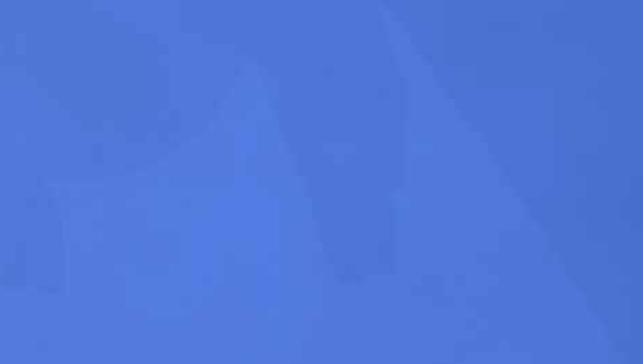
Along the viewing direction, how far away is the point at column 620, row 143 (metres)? Around 0.192 m.
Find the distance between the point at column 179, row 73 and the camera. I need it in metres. Around 0.176 m.
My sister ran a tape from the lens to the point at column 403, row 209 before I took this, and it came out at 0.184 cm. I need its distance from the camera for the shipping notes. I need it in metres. 0.184 cm can't be right. It looks like about 0.184 m.
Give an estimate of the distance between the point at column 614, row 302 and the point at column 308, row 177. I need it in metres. Around 0.093 m.
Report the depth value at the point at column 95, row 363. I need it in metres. Around 0.174 m.
